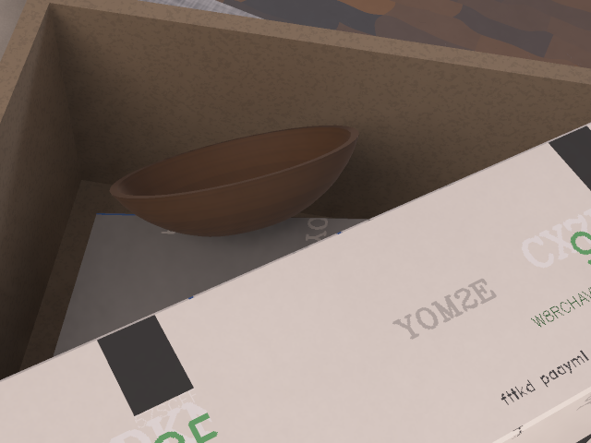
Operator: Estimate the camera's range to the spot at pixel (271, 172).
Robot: 37.6 cm
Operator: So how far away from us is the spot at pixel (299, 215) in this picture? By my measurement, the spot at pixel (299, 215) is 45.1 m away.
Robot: About 45.1 cm, going by the photo. Is 45.1 m a typo?
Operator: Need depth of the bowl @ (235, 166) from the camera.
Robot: 38.1 cm
